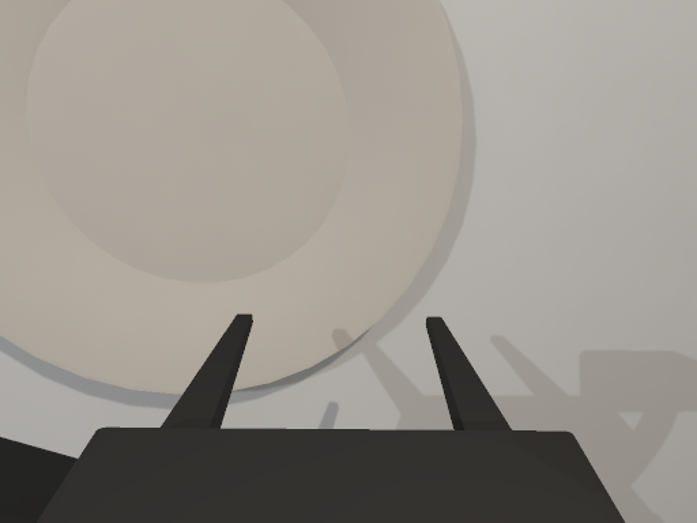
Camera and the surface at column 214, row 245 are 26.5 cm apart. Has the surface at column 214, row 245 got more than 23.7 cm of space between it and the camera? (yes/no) yes
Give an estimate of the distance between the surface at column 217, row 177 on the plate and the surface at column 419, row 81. 15.1 cm
